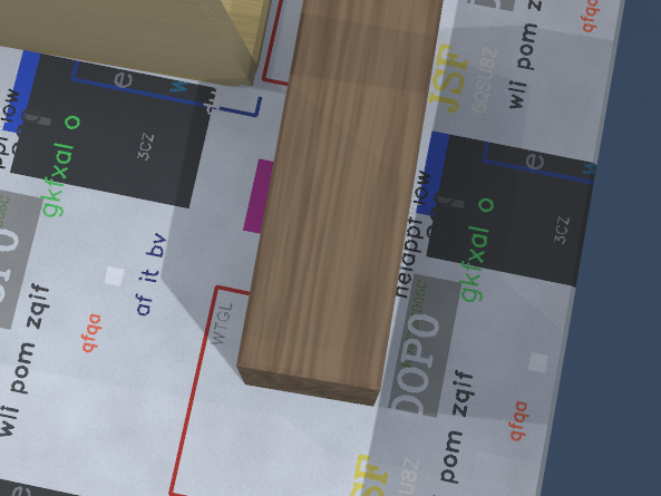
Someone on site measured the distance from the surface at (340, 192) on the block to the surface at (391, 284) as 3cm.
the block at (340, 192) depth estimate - 39cm
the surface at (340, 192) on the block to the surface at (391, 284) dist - 3cm
